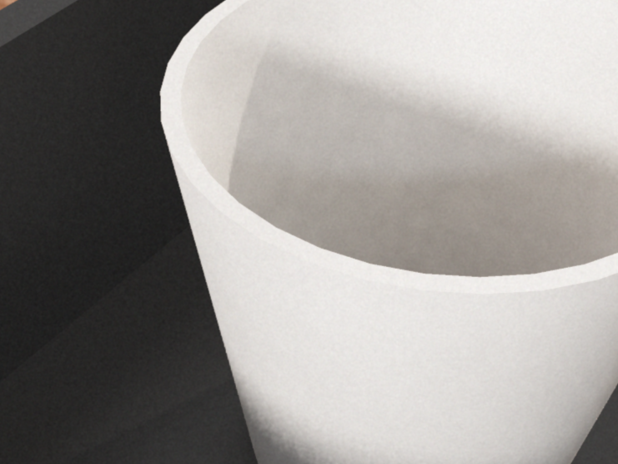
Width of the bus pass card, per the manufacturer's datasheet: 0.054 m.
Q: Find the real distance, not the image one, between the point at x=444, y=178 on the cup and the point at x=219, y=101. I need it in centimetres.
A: 5.5
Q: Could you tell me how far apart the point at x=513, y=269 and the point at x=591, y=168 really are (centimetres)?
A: 3
